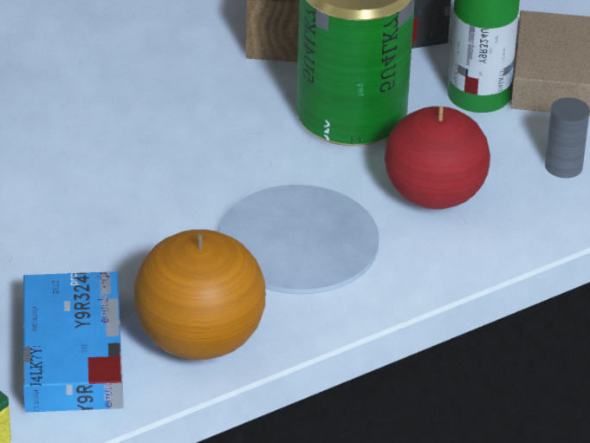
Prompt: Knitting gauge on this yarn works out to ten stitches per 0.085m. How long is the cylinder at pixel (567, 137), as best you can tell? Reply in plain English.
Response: The span of the cylinder at pixel (567, 137) along its longest direction is 0.05m.

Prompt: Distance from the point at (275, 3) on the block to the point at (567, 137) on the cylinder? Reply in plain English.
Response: From the point at (567, 137) on the cylinder to the point at (275, 3) on the block it is 0.22m.

